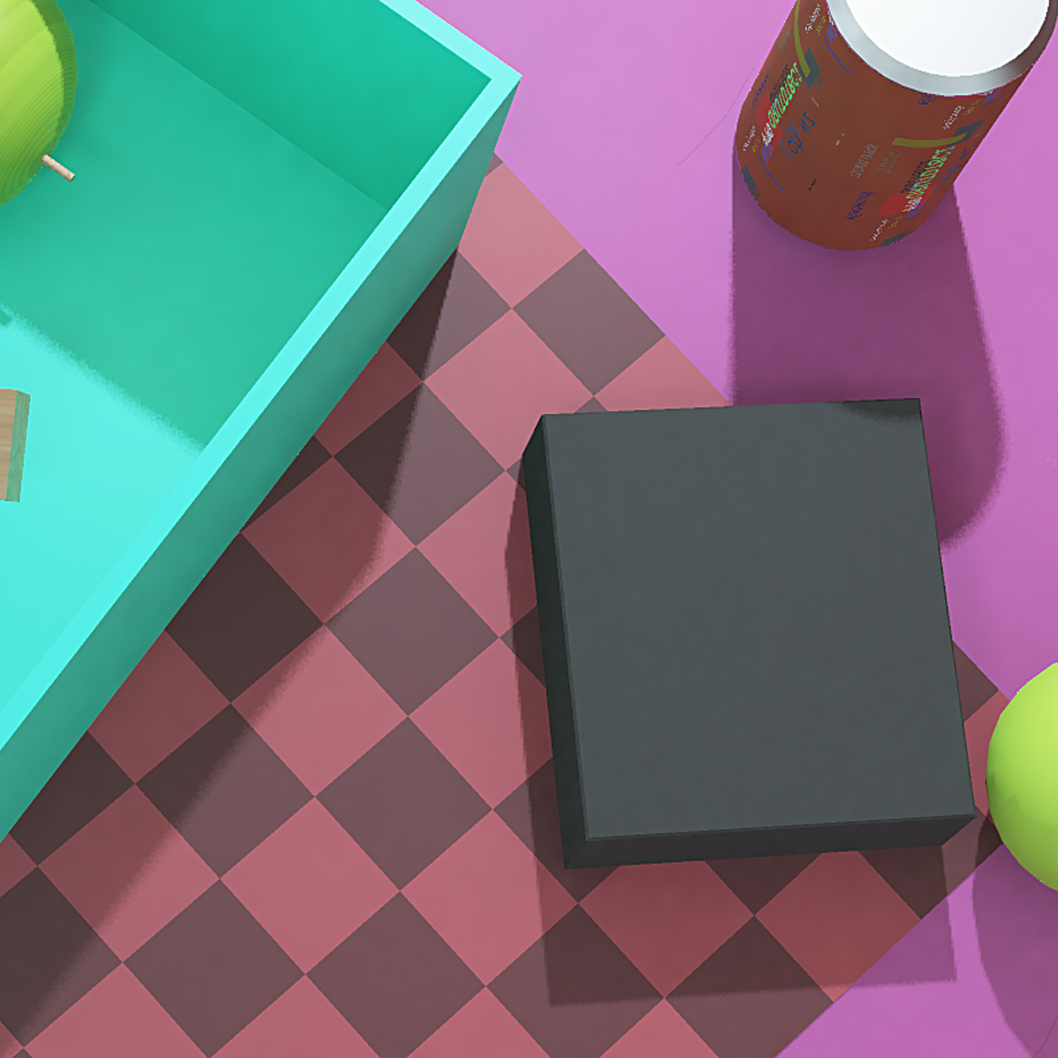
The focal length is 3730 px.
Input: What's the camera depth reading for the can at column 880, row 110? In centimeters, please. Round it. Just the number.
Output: 102
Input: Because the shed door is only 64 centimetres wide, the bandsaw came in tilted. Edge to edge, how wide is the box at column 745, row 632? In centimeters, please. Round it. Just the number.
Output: 11
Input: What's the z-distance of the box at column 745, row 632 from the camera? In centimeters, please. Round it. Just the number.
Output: 103
